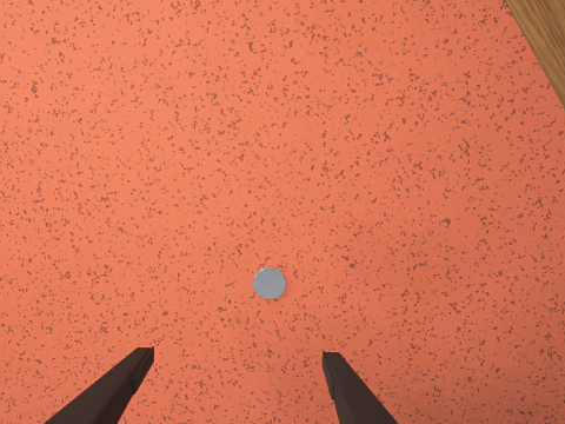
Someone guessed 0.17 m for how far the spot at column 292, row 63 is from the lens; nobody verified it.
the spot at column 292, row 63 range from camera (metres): 0.221
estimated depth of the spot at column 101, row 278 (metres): 0.233
